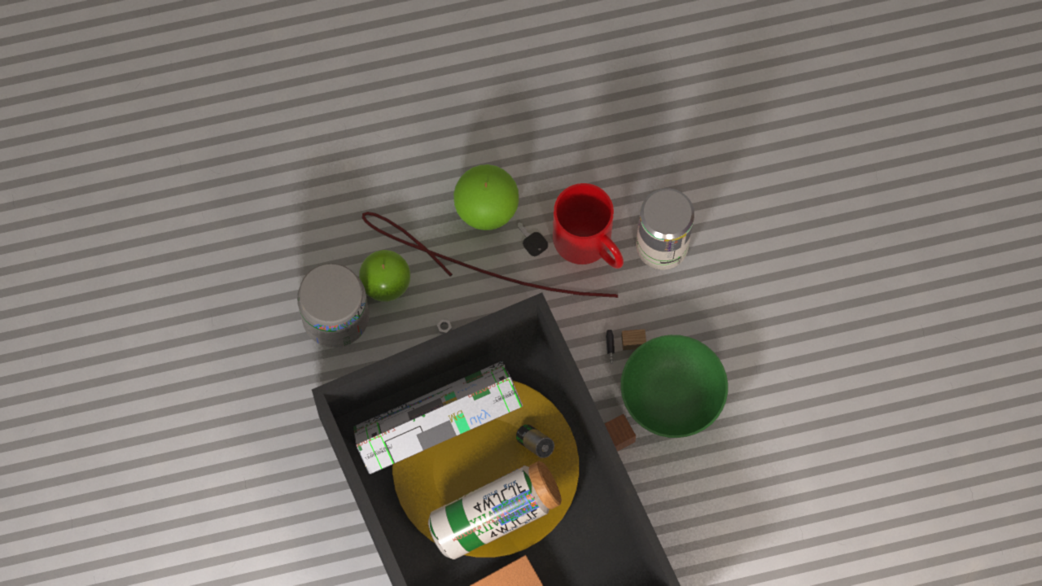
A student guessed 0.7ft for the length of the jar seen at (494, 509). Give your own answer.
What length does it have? 0.5ft
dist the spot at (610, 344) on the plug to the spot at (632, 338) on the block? 0.1ft
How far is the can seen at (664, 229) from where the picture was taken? 9.9ft
